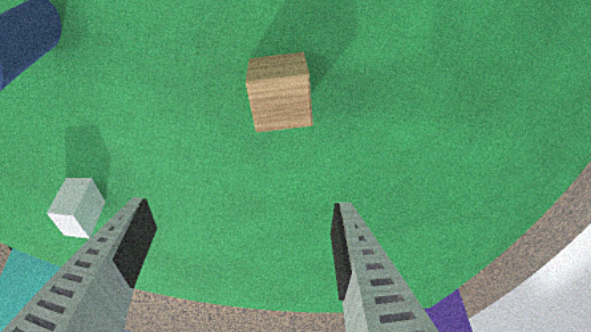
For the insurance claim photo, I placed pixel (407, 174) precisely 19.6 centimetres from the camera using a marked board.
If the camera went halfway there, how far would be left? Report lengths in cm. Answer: 9.8 centimetres
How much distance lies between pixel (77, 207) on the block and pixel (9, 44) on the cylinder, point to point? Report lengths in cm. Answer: approximately 11.7 centimetres
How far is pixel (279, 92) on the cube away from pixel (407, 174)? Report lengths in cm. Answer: approximately 11.7 centimetres
